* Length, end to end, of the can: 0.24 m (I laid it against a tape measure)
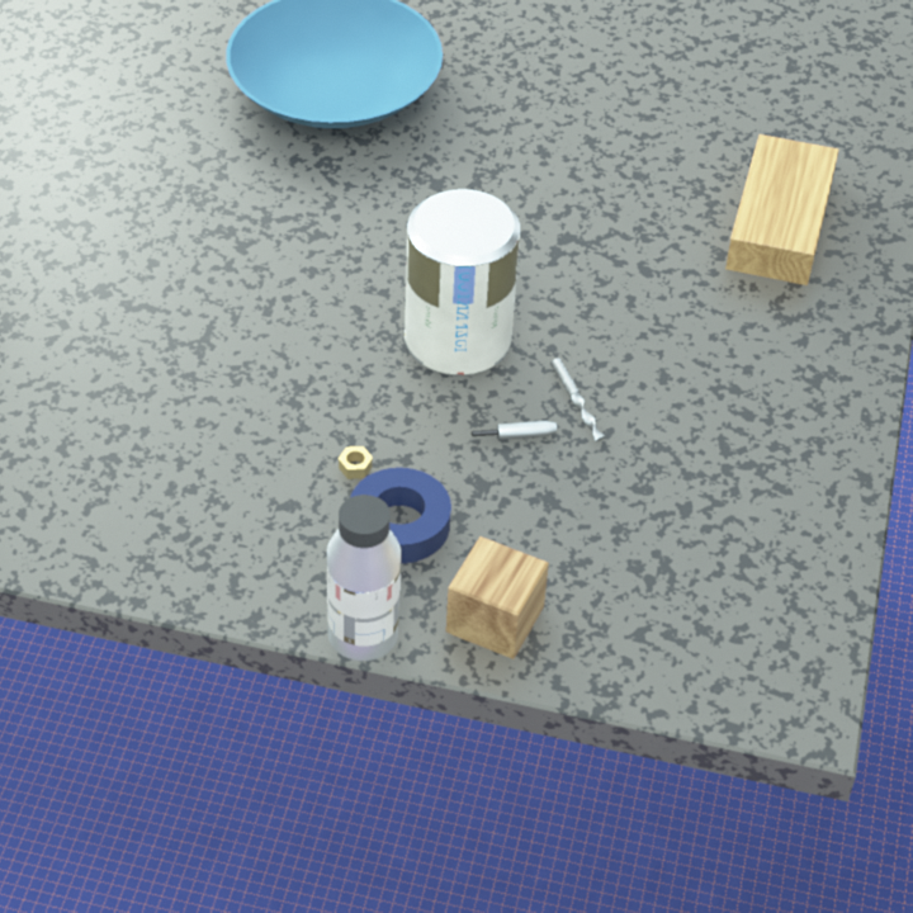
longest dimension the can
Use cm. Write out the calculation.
Real size: about 24.0 cm (as stated)
Answer: 24.0 cm
